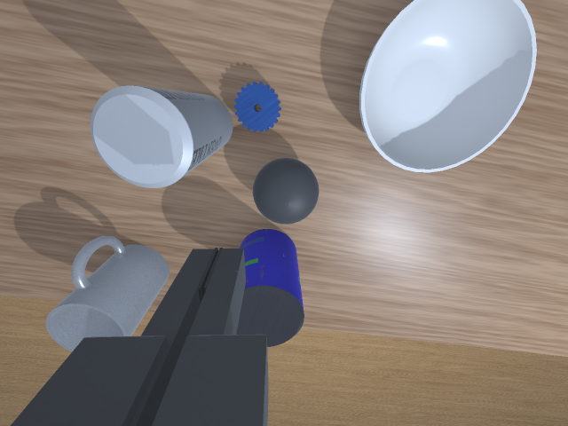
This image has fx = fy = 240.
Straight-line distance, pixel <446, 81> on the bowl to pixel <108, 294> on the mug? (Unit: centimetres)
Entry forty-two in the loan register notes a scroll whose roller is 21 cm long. About 38.6 cm, straight-line.
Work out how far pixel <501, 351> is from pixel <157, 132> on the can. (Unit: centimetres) Looks like 246 cm.
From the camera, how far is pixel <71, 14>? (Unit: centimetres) Roughly 20.9 cm from the viewpoint.
